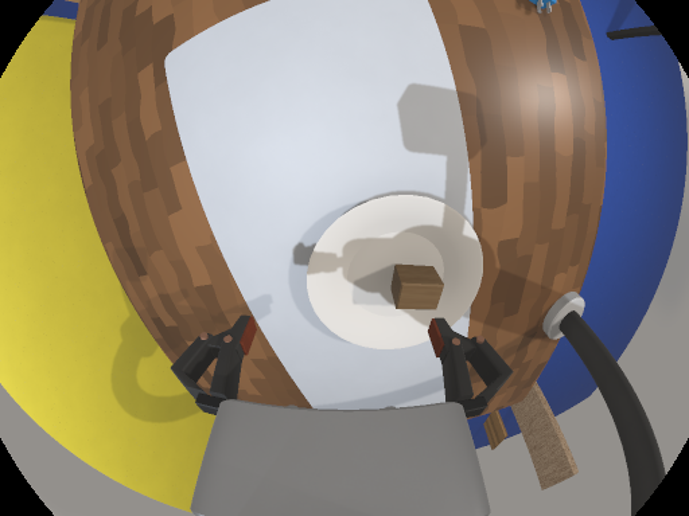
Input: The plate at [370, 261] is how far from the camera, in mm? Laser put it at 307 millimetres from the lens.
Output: 307 millimetres
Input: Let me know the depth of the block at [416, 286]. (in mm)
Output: 266 millimetres
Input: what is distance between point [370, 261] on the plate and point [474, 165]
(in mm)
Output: 180 millimetres
